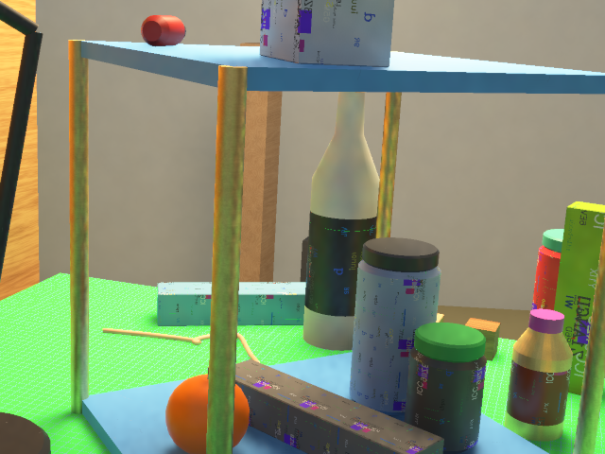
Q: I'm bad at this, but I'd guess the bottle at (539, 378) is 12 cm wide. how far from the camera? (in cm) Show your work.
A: Physical size ≈ 5.1 cm
Opposite edges: (511, 371), (569, 378)
Size in pixels = sqrt((569 - 511)^2 + (378 - 371)^2) = 58 px
Focal length ≈ 890 px
Depth = focal length * physical size / size in pixels = 890 * 5.1 / 58 = 78.3 cm
